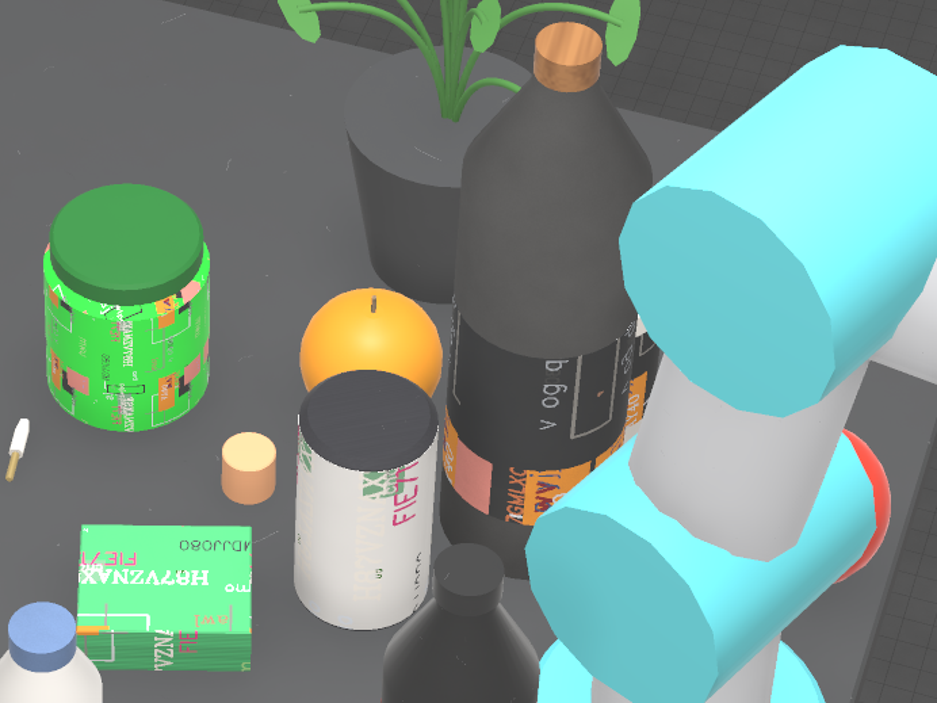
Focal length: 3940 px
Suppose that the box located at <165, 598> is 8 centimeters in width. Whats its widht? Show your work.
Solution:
Real size ≈ 8.0 cm (as stated)
So the width is 8.0 cm.
